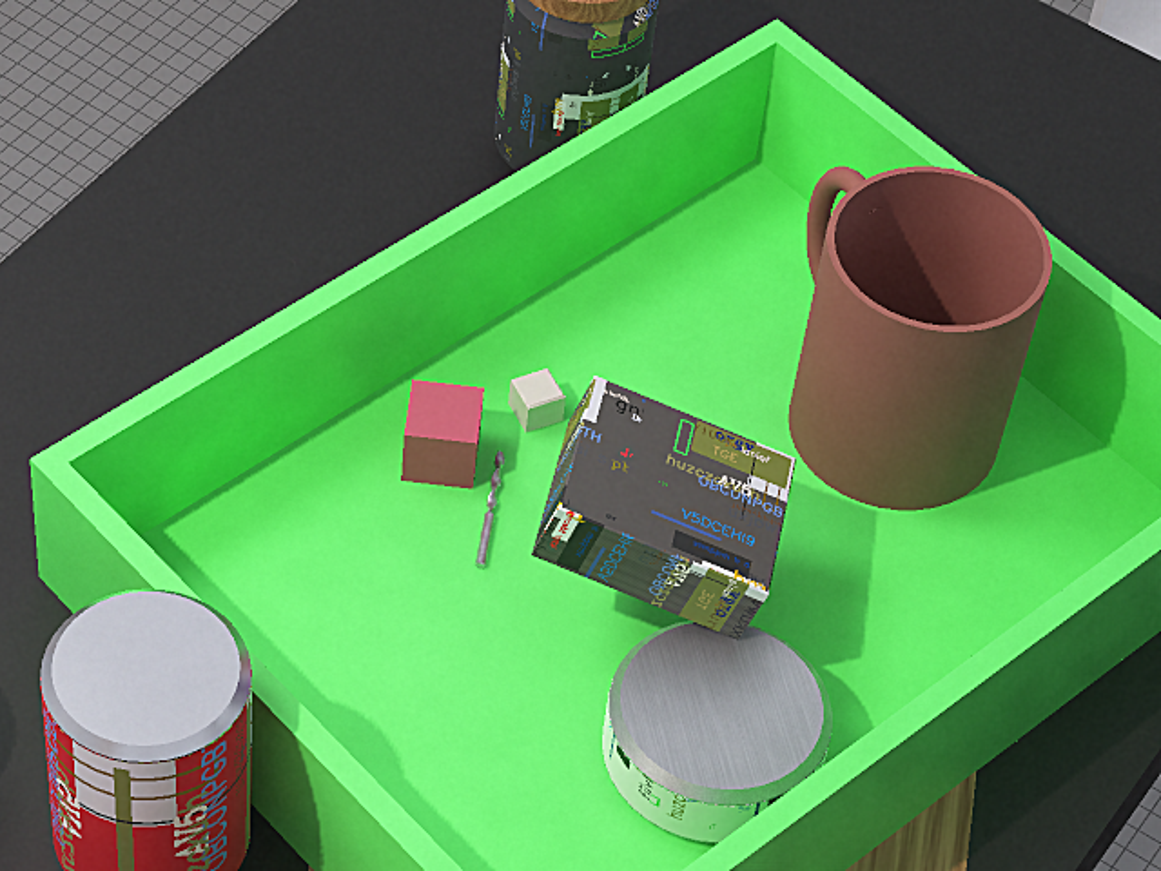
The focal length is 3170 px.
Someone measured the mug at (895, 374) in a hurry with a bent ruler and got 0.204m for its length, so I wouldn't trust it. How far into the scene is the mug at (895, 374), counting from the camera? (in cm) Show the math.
Real size ≈ 14.0 cm
Edges: (904, 508), (936, 167)
Apparent size = √((936 - 904)² + (508 - 167)²) = 342 px
Distance from the camera = focal length × real size / apparent size = 3170 × 14.0 / 342 = 129.8 cm
